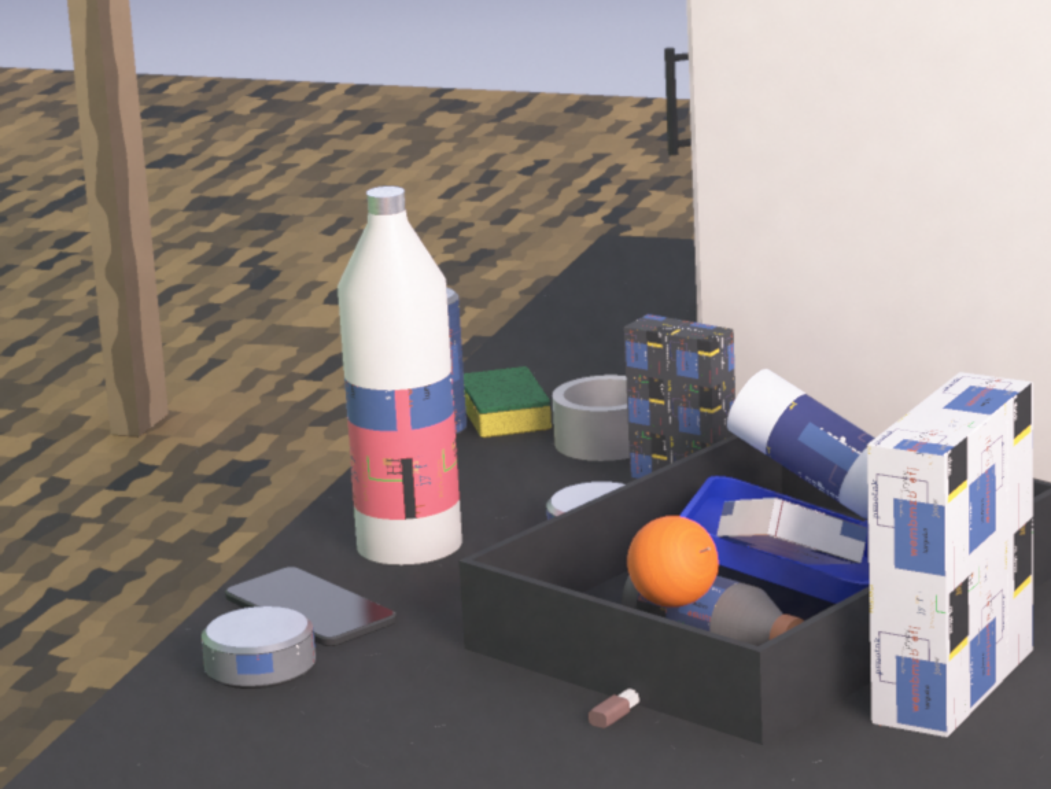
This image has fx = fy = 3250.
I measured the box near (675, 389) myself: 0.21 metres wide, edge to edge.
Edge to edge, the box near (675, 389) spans 0.21 metres.
